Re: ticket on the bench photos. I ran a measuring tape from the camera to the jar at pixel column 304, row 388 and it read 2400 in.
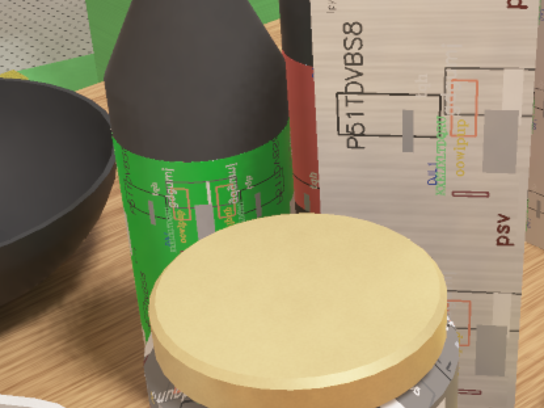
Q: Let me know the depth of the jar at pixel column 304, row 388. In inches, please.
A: 2400 in can't be right. It looks like about 11.3 in.
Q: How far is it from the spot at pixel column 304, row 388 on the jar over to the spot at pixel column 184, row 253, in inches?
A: 2.8 in
